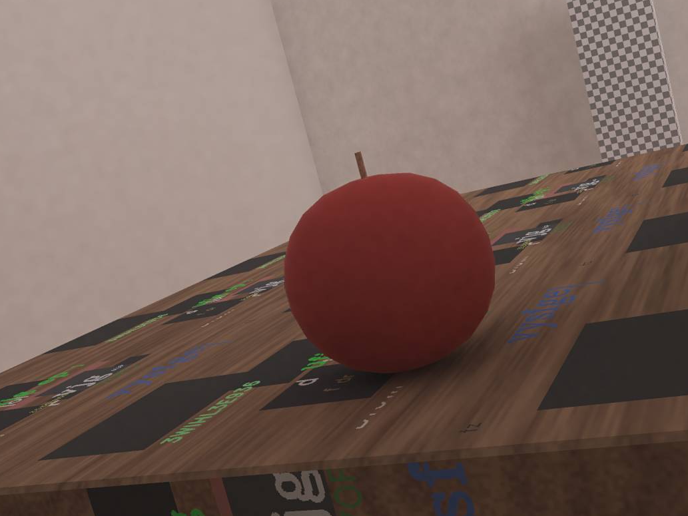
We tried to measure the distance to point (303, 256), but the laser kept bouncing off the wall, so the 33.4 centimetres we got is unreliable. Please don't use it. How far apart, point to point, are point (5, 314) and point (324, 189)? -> 170.9 centimetres
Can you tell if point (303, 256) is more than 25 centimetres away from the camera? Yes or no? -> yes
